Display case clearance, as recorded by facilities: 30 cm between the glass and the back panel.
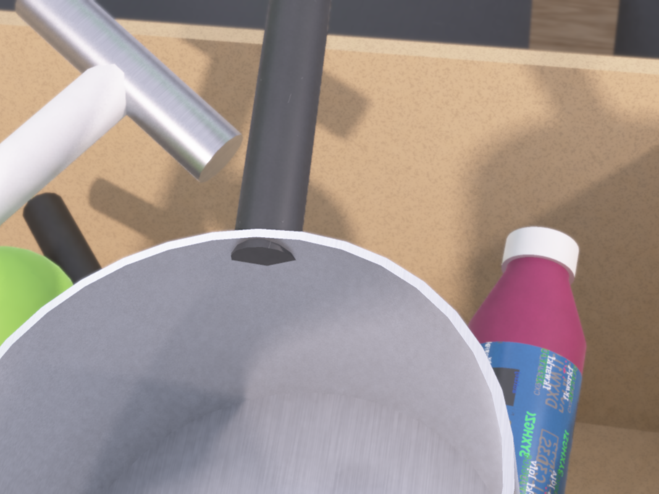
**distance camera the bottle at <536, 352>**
50.1 cm

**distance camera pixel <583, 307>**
67.7 cm

